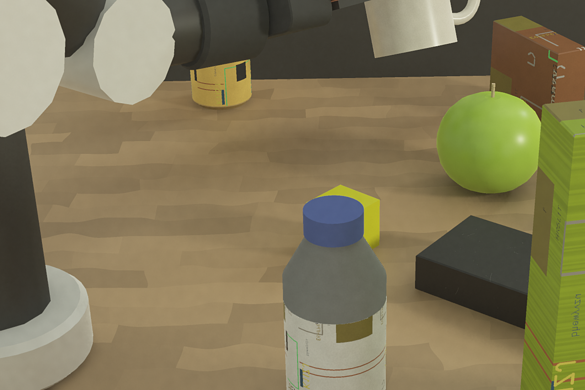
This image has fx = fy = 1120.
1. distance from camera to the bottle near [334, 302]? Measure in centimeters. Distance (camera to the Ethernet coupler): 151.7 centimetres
~54.4 centimetres.
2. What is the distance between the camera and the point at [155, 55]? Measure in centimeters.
~75.5 centimetres.
